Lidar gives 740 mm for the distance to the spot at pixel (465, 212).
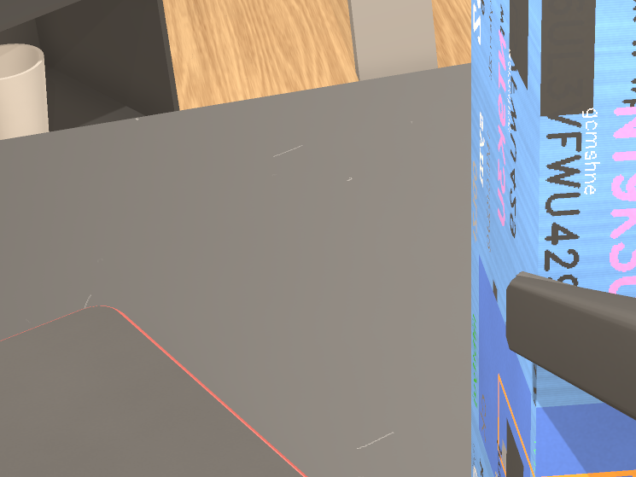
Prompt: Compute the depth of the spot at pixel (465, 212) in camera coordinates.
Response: 740 mm

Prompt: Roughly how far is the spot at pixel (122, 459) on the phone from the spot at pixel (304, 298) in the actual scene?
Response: 102 mm

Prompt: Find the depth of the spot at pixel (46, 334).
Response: 687 mm

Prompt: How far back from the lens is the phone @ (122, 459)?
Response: 625 mm

